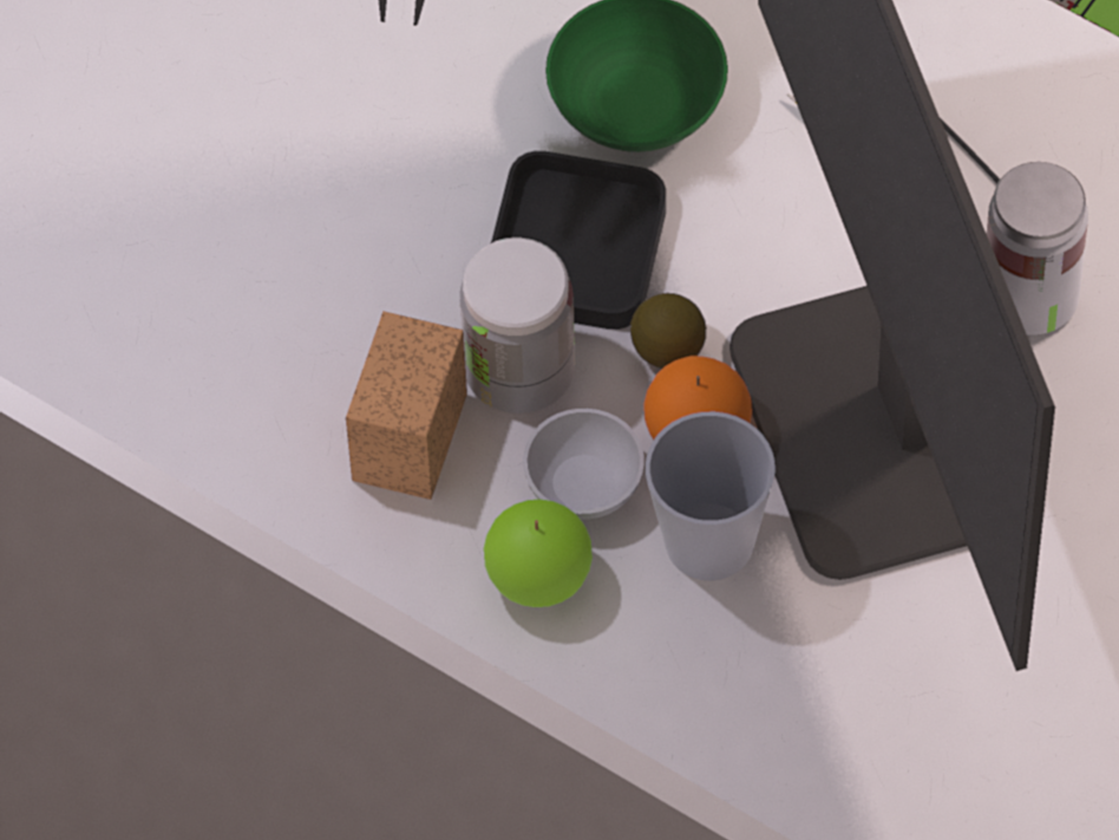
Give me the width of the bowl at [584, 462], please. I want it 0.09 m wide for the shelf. Approx. 0.08 m.
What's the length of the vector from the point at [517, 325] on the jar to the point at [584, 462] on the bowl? Approx. 0.13 m.
